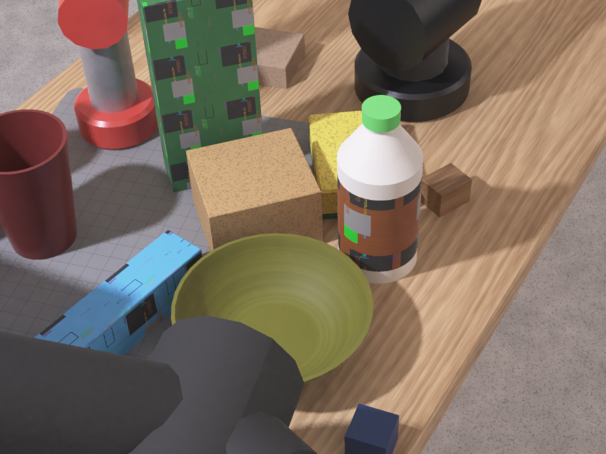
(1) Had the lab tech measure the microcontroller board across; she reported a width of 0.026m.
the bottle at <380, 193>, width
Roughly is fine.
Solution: 0.07m
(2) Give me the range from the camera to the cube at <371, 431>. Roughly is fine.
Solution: 0.74m
